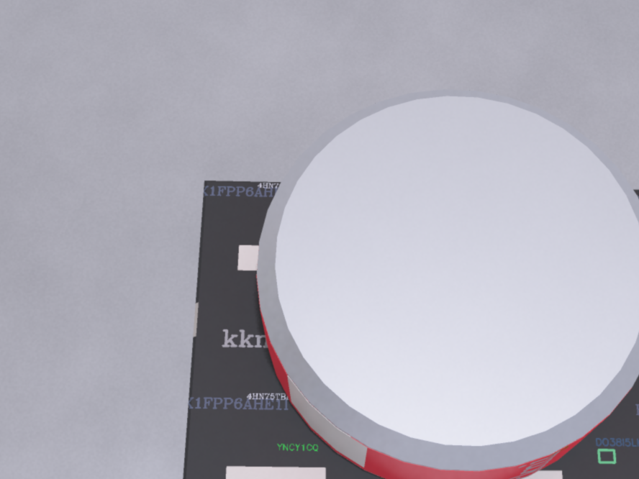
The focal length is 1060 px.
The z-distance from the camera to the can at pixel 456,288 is 8.5 inches.
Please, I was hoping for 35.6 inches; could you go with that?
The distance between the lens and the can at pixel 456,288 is 8.5 inches.
